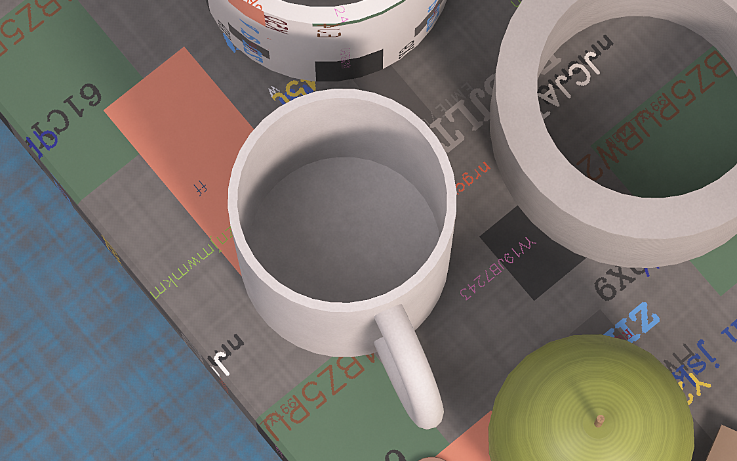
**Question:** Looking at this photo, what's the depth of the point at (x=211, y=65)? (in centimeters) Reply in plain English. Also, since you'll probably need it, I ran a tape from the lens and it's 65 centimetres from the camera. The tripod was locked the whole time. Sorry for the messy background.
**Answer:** According to the information above, 65 centimetres.

